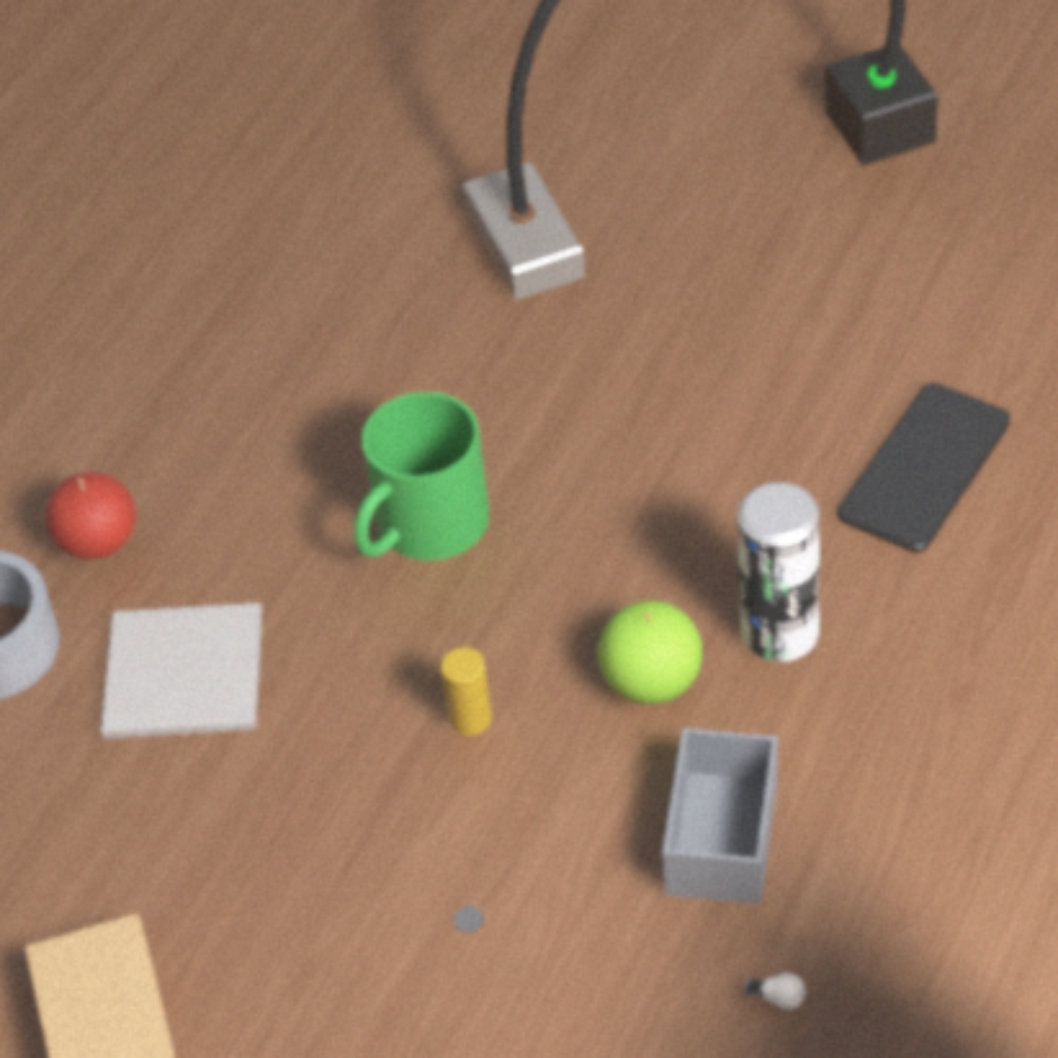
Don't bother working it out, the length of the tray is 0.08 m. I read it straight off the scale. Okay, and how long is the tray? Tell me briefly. The longest visible dimension of the tray is 0.08 m.
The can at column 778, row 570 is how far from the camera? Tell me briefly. The can at column 778, row 570 has a depth from the camera of 1.4 m.
